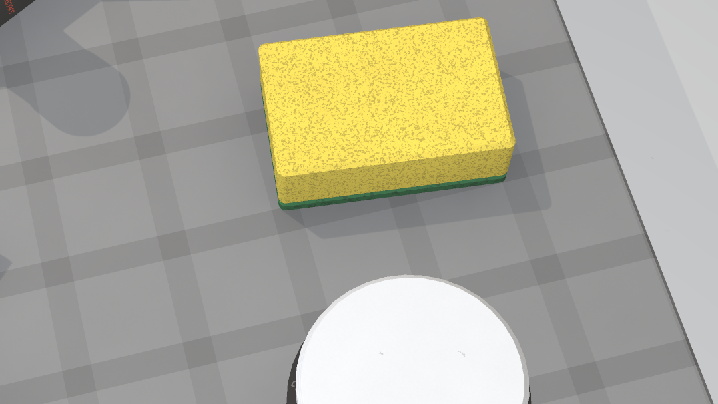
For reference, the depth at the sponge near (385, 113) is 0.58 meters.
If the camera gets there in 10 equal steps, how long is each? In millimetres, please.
58
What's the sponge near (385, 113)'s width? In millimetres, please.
73
